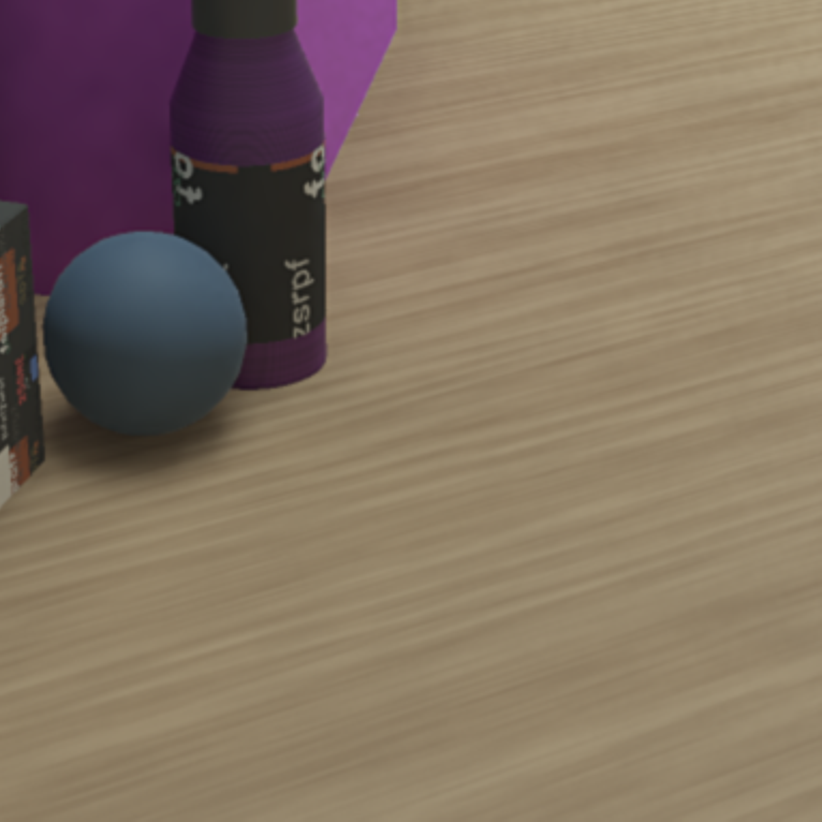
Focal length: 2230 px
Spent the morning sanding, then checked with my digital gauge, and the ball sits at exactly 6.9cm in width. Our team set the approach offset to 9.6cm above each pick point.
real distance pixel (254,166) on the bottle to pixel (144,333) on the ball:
7.8cm
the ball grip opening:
6.9cm
